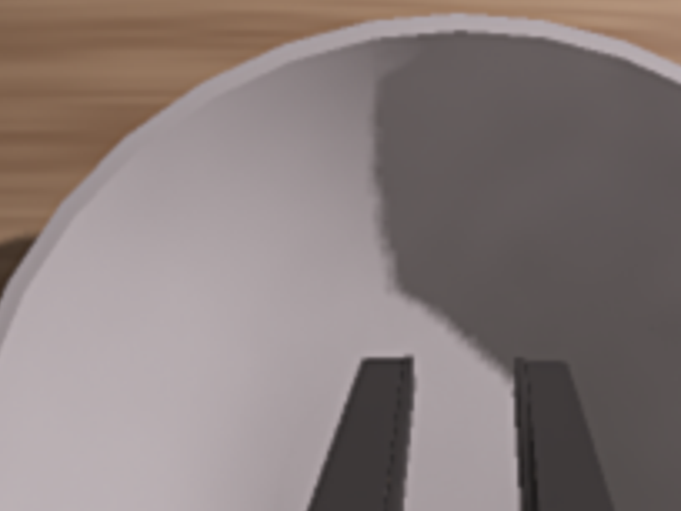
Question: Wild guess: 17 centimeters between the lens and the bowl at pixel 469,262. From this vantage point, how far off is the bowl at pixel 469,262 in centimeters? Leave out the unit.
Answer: 18

